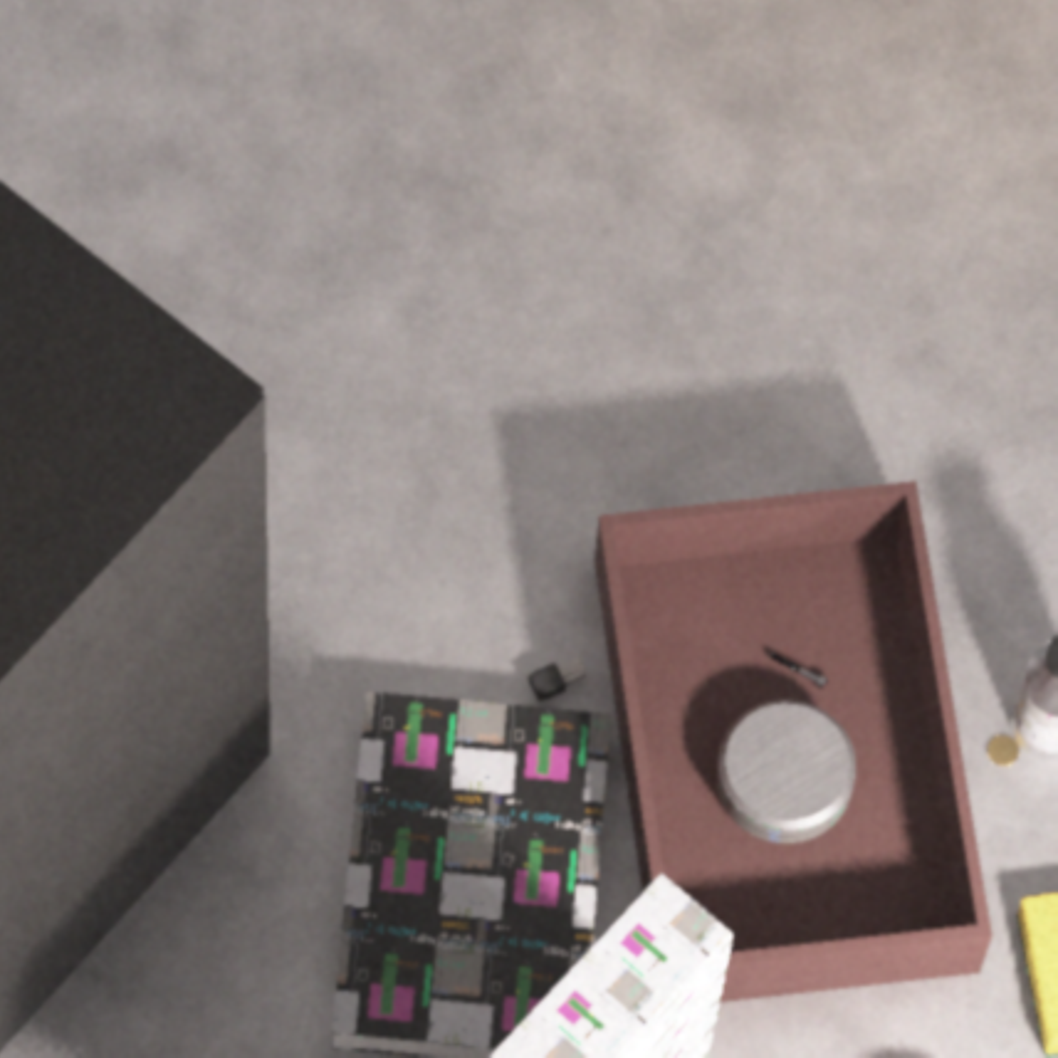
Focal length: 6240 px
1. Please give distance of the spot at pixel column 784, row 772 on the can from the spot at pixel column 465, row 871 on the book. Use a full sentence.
From the spot at pixel column 784, row 772 on the can to the spot at pixel column 465, row 871 on the book it is 0.7 ft.
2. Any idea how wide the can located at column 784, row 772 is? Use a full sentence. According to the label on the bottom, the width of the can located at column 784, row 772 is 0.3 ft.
The width across the can located at column 784, row 772 works out to 0.3 ft.
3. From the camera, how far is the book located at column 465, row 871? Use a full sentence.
The distance from the camera to the book located at column 465, row 871 is 13.7 ft.
